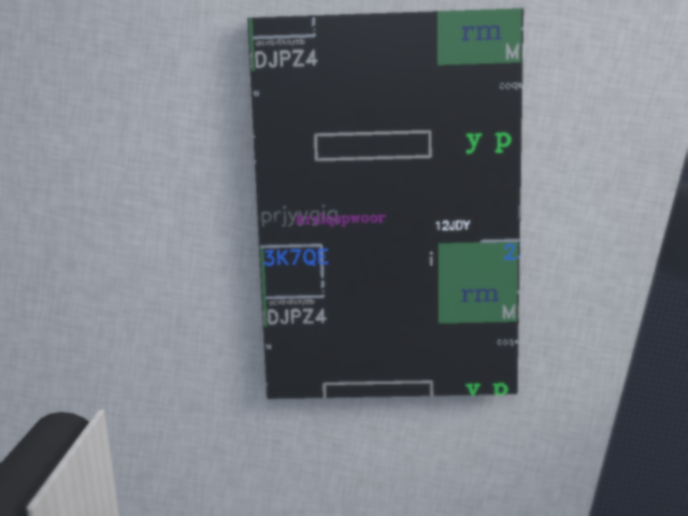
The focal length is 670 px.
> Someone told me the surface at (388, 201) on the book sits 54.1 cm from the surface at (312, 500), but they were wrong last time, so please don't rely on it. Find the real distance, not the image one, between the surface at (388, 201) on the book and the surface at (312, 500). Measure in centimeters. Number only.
19.9
